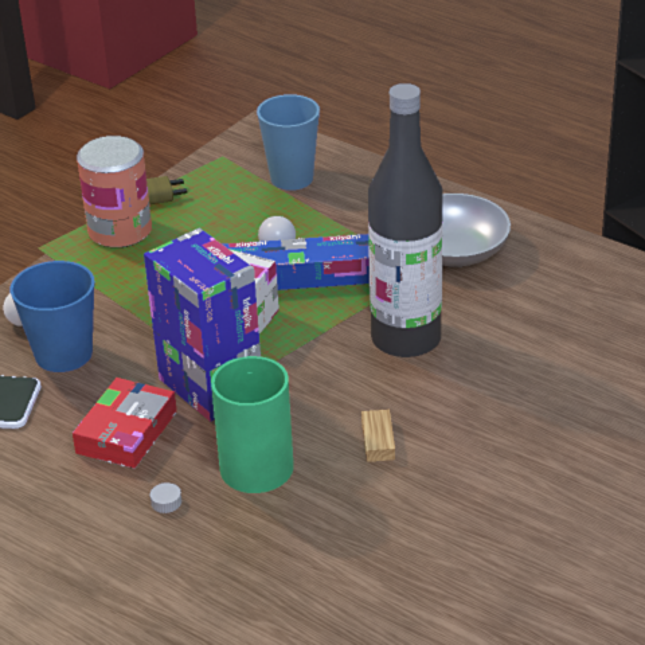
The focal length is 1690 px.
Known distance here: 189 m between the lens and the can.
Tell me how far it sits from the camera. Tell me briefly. 189 m can't be right. It looks like about 189 cm.
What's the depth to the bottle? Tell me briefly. Estimated at 170 cm.
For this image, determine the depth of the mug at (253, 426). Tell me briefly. The mug at (253, 426) sits about 157 cm away.
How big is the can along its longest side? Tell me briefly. Around 13 cm long.
